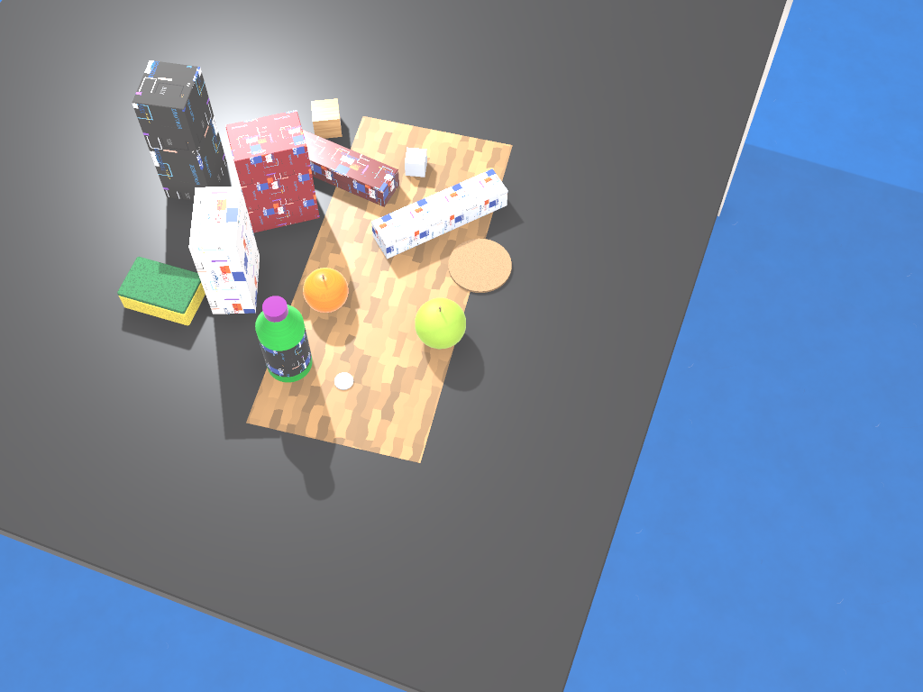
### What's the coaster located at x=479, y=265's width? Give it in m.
0.09m

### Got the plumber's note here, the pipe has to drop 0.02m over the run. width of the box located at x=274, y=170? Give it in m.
0.09m

